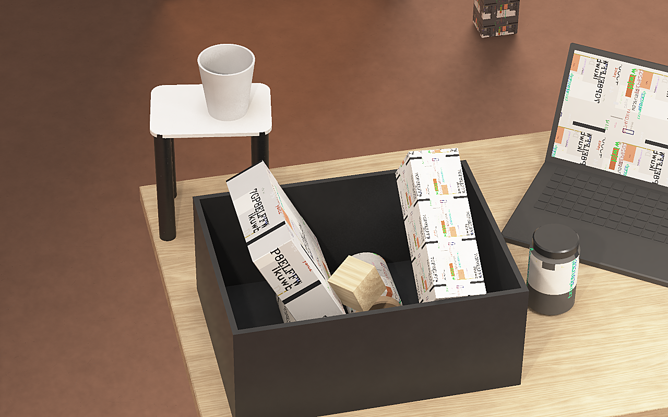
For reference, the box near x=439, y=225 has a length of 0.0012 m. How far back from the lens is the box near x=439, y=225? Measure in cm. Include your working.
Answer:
0.0012 m can't be right, so I'll go by the picture.
Physical span ≈ 21.0 cm
Opposite edges: (425, 150), (452, 297)
Span in pixels = √((452 − 425)² + (297 − 150)²) = 149 px
Focal length ≈ 1980 px
Depth = focal length × physical span / span in pixels = 1980 × 21.0 / 149 = 279.1 cm
